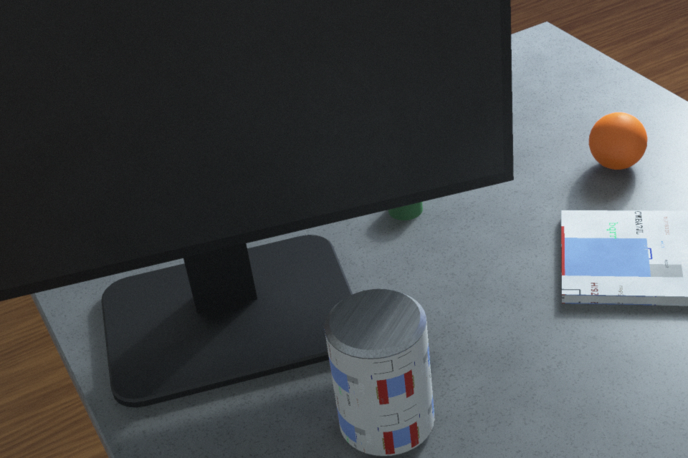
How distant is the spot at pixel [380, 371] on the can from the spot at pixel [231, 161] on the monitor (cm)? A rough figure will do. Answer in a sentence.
The 3D distance between the spot at pixel [231, 161] on the monitor and the spot at pixel [380, 371] on the can comes to 22 centimeters.
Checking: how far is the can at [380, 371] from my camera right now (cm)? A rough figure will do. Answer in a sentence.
The depth of the can at [380, 371] is 76 centimeters.
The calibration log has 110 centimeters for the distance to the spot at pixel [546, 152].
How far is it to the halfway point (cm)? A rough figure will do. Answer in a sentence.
That comes to 55 centimeters.
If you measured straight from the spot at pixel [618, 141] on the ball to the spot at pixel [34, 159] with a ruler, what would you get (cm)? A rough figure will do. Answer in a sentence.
In the real scene, the spot at pixel [618, 141] on the ball and the spot at pixel [34, 159] are separated by 54 centimeters, point to point.
